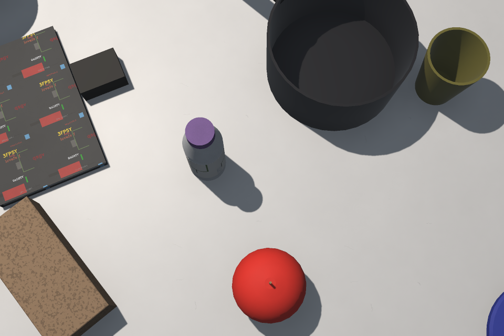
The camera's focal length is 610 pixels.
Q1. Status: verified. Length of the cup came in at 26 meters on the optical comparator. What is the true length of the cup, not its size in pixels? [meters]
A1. That 26 meters doesn't fit this picture. I'd estimate 0.098 meters.

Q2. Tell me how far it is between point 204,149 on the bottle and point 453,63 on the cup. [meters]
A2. 0.333 meters.

